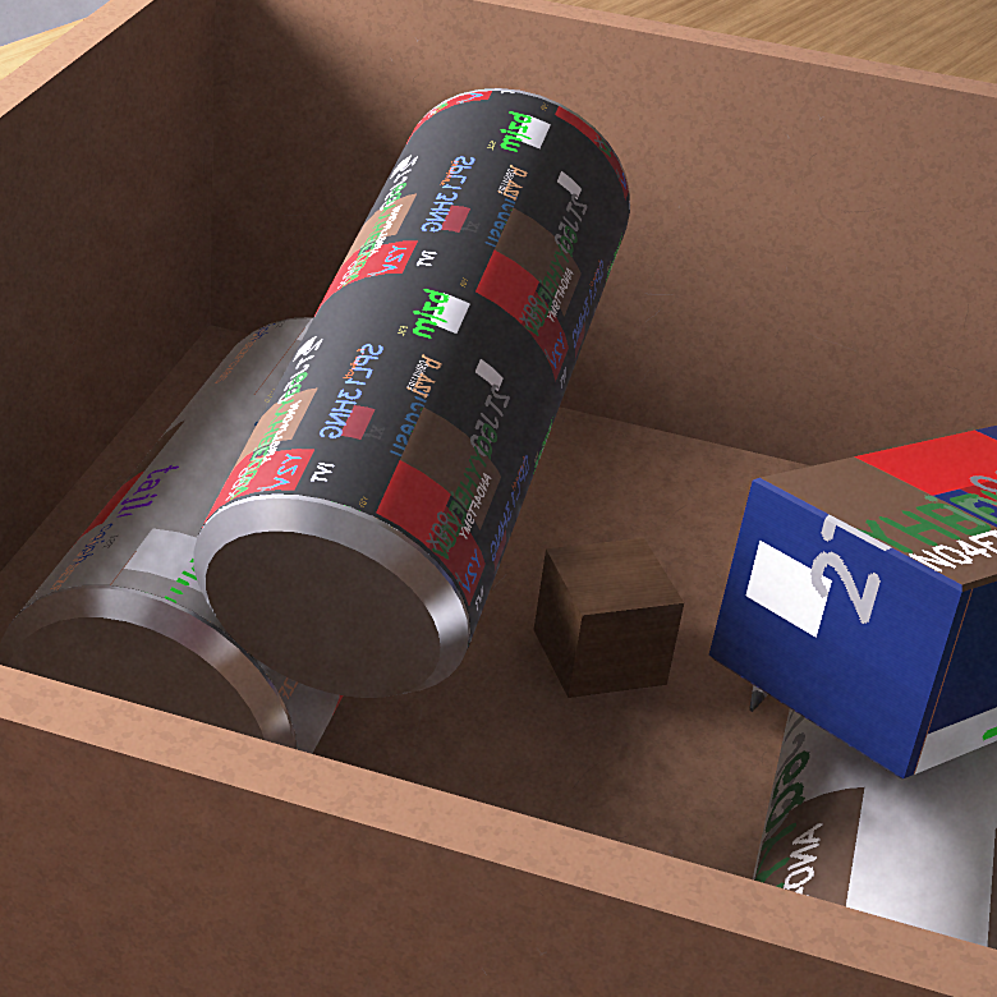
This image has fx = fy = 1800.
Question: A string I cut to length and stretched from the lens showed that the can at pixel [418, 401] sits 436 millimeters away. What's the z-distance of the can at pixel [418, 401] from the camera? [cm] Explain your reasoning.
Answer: Distance from the camera = 43.6 cm (your figure)
Answer: 43.6 cm
